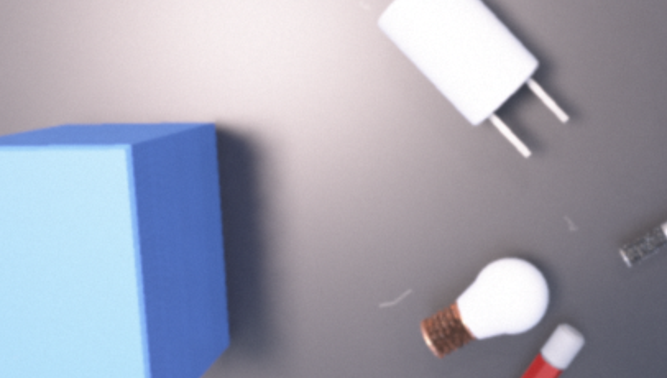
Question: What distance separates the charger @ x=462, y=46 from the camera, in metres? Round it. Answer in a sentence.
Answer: Measured from the camera, the charger @ x=462, y=46 is 0.2 m away.

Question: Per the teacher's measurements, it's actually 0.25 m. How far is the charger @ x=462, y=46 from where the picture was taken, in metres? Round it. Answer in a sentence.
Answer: The camera sees the charger @ x=462, y=46 at a depth of 0.25 m.

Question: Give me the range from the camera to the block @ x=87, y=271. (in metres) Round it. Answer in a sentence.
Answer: Along the camera's viewing axis, the block @ x=87, y=271 is 0.24 m out.

